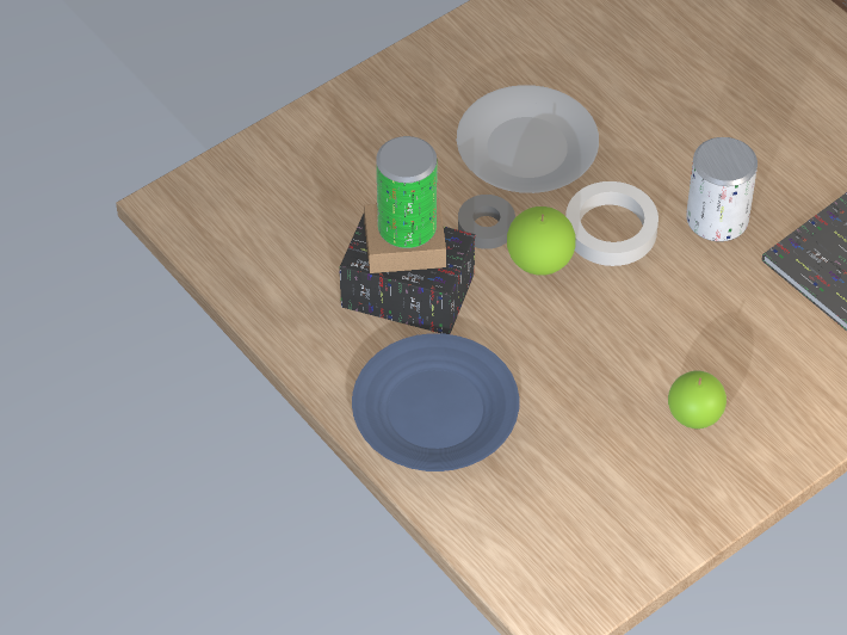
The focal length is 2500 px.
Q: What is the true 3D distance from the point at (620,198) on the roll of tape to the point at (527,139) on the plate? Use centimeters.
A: Somewhere around 15 cm.
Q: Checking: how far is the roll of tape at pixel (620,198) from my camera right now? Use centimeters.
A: I'd say 296 cm.
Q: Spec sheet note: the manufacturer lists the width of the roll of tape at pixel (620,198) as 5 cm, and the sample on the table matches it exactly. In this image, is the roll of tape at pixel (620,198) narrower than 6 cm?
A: Yes.
